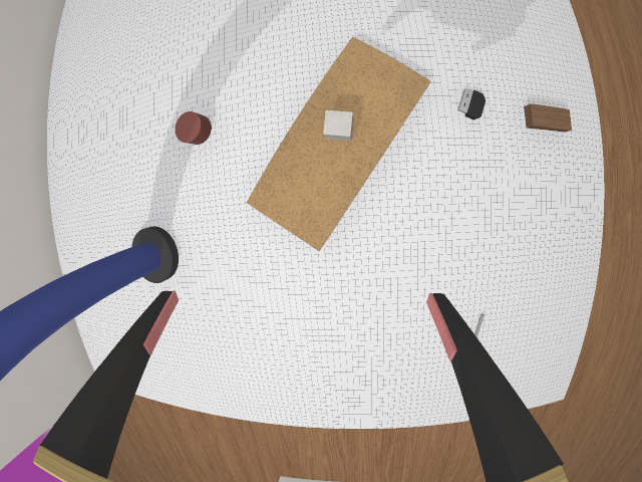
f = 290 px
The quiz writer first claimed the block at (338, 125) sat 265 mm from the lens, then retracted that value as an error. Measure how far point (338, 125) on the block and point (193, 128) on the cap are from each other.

My estimate is 197 mm.

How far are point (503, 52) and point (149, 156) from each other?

Looks like 544 mm.

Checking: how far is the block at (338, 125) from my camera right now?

That's 296 mm.

